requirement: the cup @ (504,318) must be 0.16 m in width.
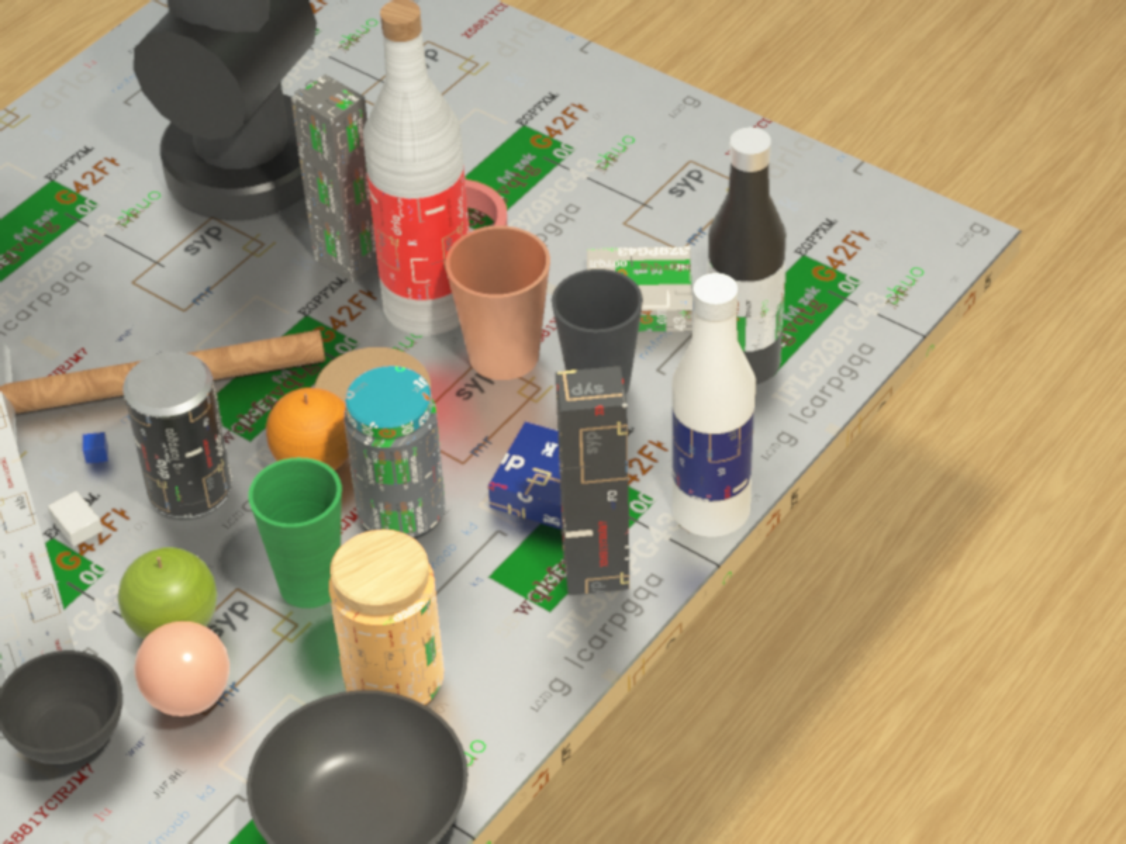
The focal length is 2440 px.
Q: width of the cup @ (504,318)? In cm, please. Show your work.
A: Distance from the camera ≈ 190.7 cm
Opposite edges: (455, 303), (545, 303)
Apparent span = 545 - 455 = 90 px
Actual span = distance from the camera × apparent span / focal length = 190.7 × 90 / 2440 = 7.0 cm
